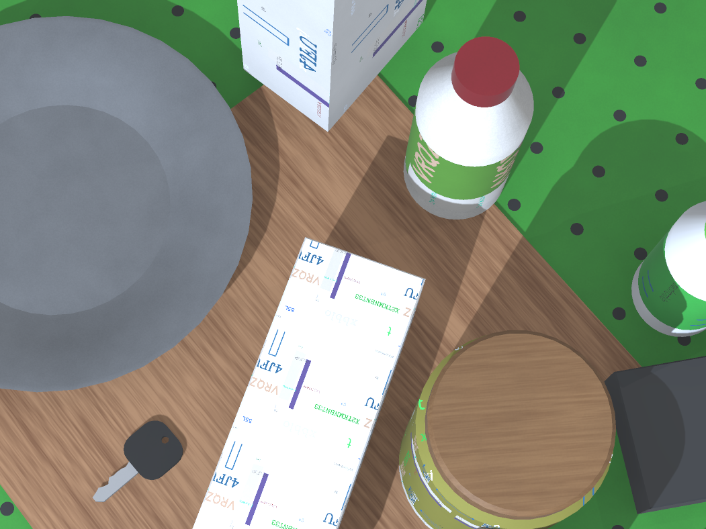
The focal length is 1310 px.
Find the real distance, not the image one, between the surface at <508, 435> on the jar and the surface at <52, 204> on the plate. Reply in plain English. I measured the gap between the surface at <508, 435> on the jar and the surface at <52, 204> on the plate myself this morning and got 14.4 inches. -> In the real scene, the surface at <508, 435> on the jar and the surface at <52, 204> on the plate are separated by 14.4 inches, point to point.
